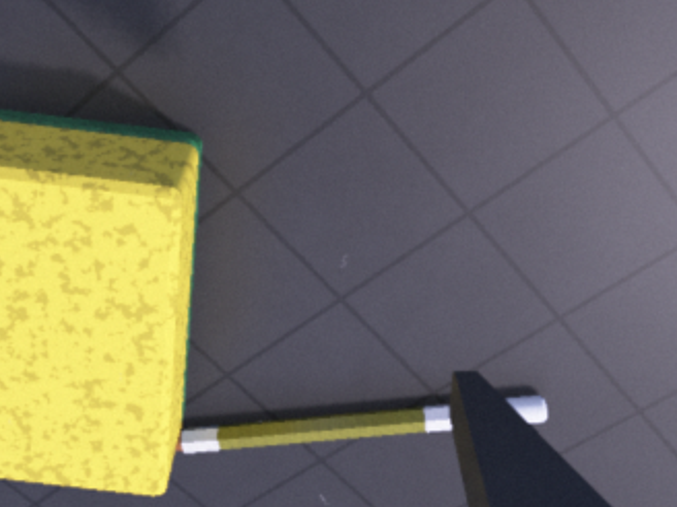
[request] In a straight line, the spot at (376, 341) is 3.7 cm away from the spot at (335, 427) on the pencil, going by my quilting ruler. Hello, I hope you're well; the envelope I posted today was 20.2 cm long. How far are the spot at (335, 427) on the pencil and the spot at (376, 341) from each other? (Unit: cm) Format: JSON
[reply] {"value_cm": 3.7}
